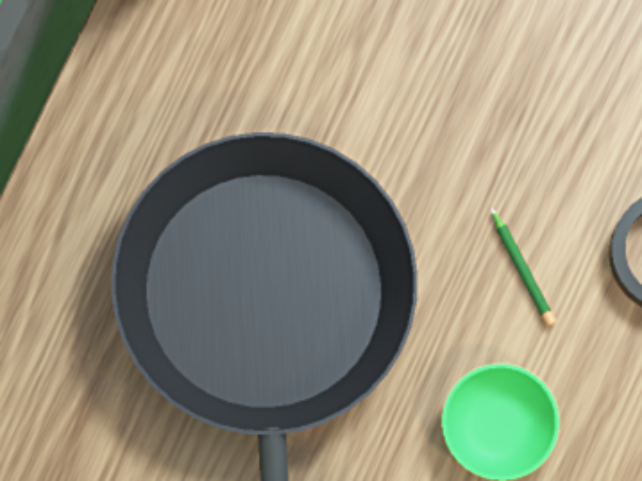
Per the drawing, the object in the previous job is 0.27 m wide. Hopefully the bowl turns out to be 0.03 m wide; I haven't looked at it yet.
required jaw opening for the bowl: 0.09 m.
